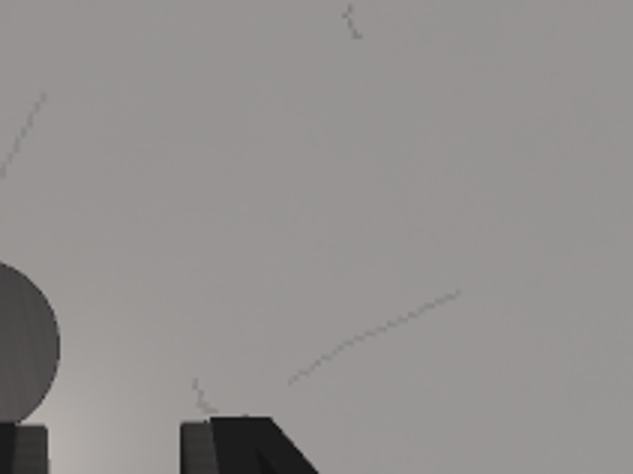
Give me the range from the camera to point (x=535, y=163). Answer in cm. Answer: 16 cm.
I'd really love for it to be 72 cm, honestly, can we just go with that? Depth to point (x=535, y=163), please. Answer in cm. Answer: 16 cm.
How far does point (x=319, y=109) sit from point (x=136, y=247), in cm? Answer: 3 cm.
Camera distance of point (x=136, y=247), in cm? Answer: 14 cm.
